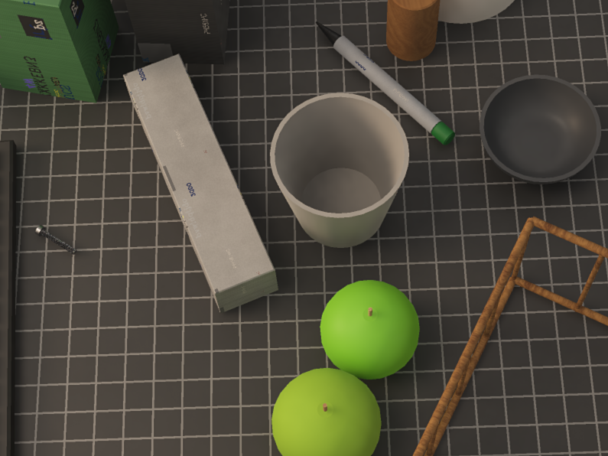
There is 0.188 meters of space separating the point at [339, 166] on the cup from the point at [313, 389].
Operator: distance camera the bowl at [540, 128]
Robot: ~0.915 meters
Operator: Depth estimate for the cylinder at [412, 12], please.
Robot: ~0.885 meters
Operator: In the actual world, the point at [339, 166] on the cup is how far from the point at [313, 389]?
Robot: 0.188 meters
